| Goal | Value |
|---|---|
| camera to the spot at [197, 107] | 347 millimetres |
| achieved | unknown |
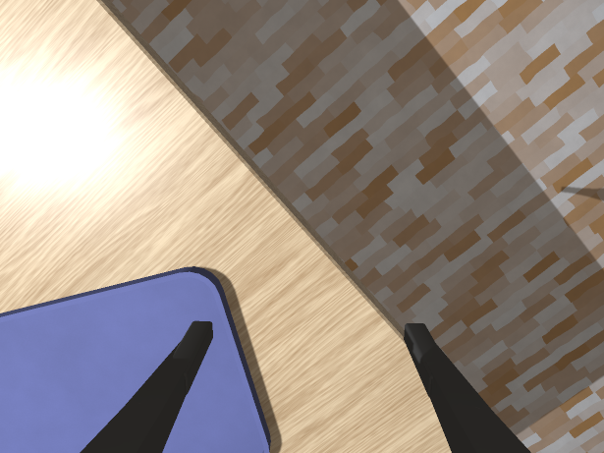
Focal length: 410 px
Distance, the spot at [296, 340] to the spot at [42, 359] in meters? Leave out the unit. 0.187
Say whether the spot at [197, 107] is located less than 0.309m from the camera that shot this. yes
